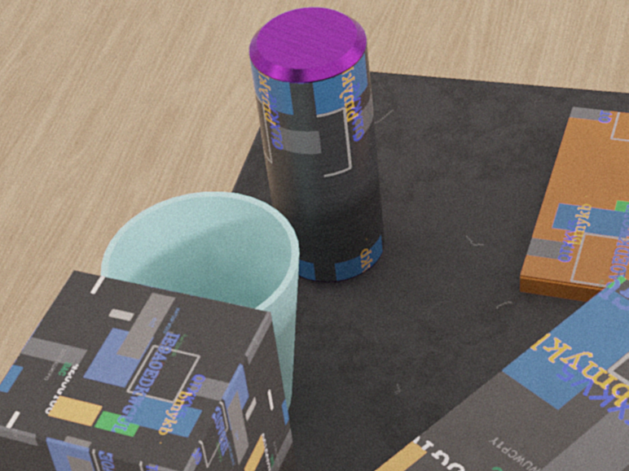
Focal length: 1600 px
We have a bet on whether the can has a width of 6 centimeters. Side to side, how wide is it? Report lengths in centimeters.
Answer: 5 centimeters
